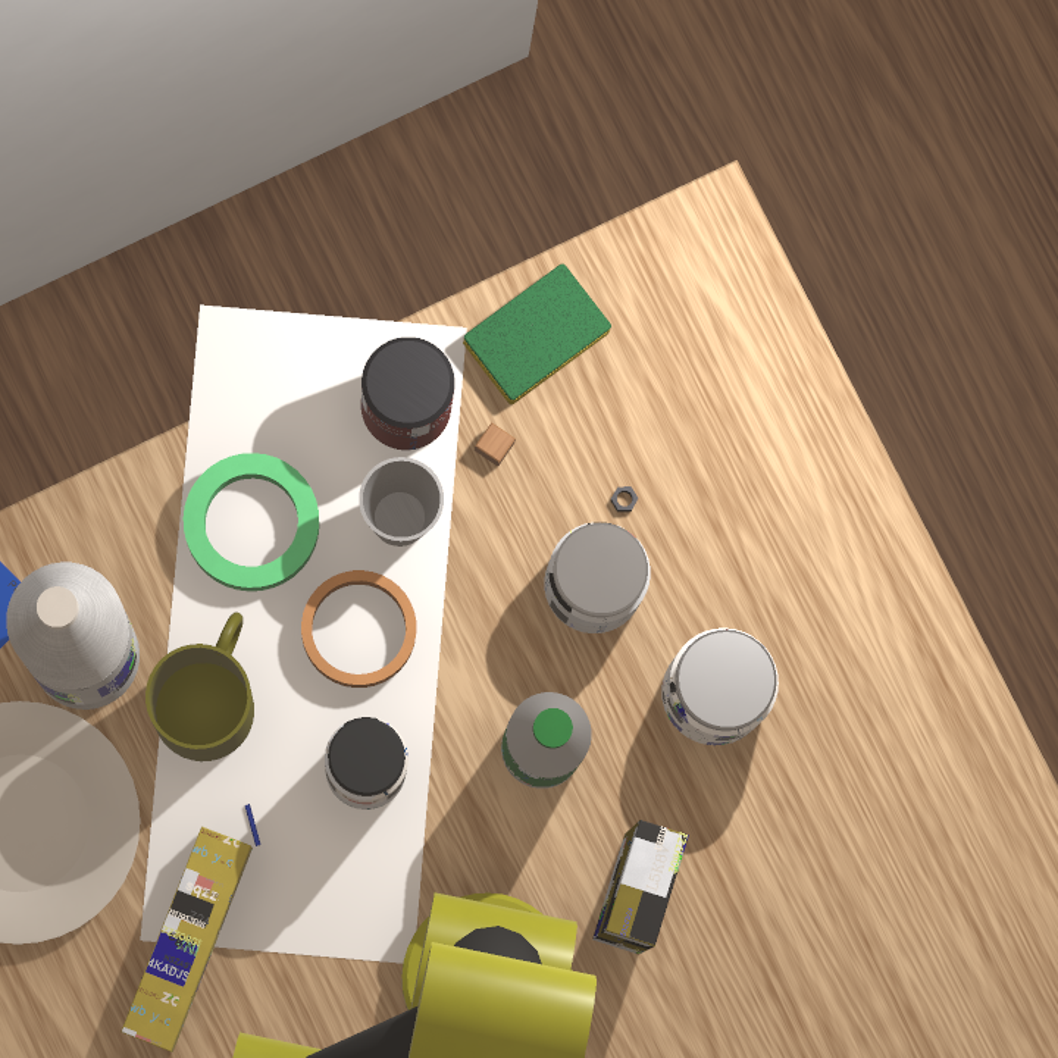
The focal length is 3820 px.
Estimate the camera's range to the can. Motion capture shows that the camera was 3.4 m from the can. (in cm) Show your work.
Distance from the camera ≈ 340.0 cm (your figure)
There's nothing to calculate: the depth is 340.0 cm.
